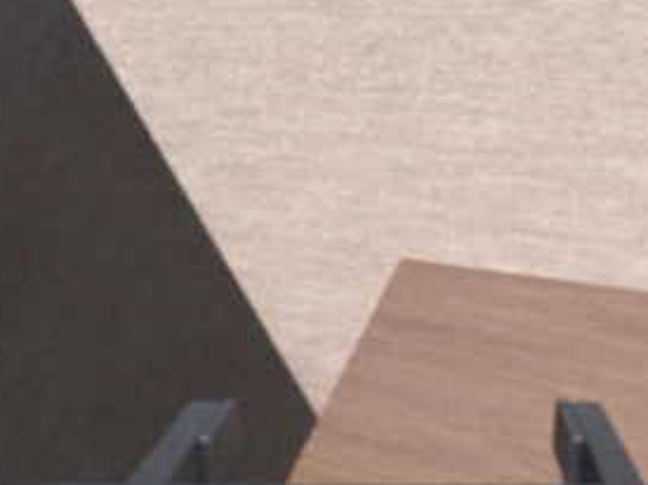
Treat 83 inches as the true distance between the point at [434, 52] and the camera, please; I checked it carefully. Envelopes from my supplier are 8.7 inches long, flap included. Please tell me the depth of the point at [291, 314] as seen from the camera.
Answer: 57.2 inches.
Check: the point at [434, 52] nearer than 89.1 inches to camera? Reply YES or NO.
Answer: YES.
